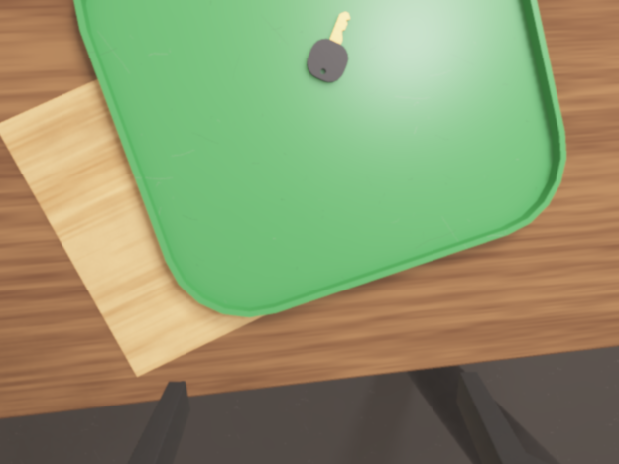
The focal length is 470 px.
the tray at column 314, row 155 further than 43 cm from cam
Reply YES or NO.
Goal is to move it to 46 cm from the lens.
NO
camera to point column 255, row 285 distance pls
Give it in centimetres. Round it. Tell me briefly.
Point column 255, row 285 sits 35 cm from the camera.
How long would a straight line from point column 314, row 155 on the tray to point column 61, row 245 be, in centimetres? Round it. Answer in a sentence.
Taking depth into account, point column 314, row 155 on the tray and point column 61, row 245 are 19 cm apart.
